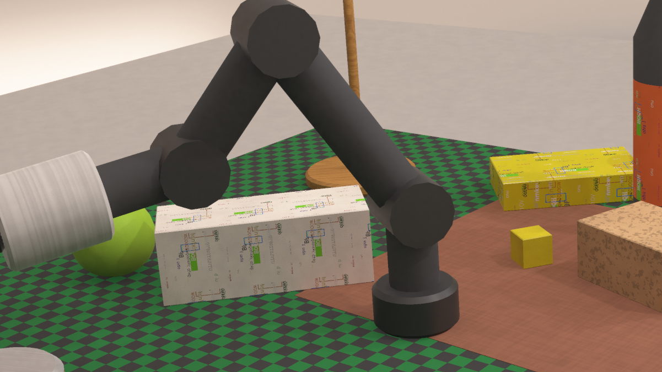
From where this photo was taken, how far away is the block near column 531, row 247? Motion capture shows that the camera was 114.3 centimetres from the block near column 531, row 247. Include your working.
Distance = 114.3 cm (given)
Answer: 114.3 cm
